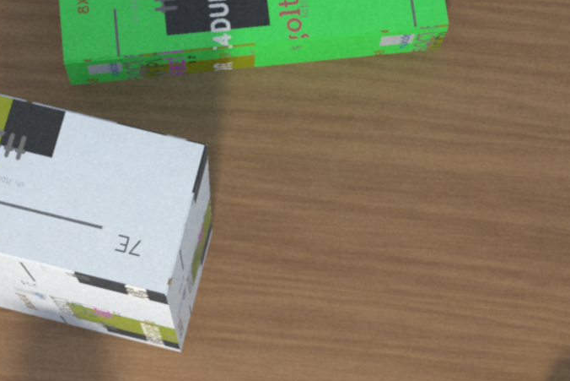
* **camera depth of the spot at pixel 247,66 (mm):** 728
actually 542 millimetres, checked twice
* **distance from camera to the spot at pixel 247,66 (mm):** 542
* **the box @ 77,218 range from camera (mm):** 401
